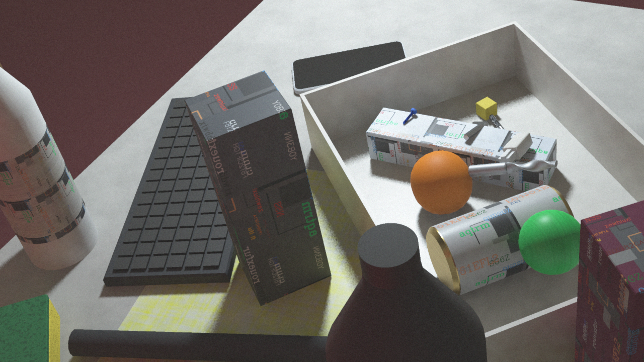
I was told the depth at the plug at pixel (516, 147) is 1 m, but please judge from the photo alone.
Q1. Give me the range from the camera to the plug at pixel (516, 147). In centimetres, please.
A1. 83.1 cm

